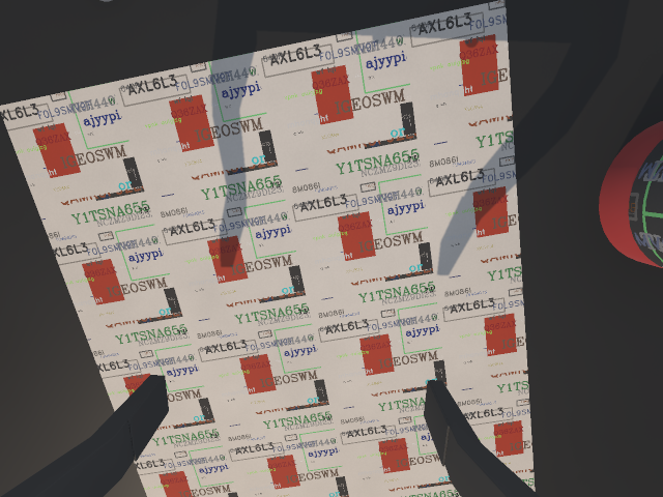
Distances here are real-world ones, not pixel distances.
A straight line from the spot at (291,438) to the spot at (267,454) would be 1.6 centimetres long.
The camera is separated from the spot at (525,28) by 12.9 centimetres.
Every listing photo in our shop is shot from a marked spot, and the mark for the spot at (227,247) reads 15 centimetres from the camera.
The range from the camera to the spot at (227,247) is 15 centimetres.
